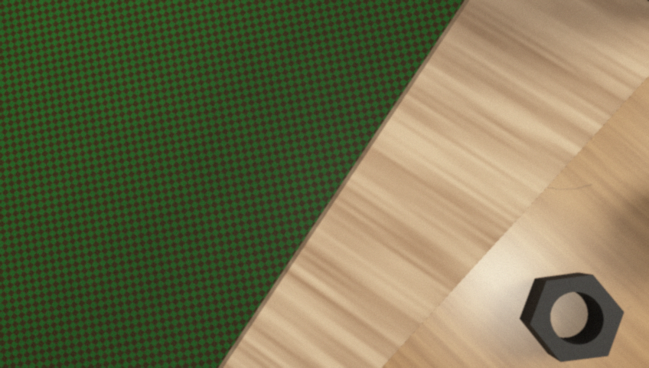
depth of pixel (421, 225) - 0.258 meters
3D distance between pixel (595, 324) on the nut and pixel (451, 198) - 0.077 meters
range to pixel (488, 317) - 0.252 meters
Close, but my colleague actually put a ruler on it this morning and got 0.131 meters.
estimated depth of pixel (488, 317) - 0.131 meters
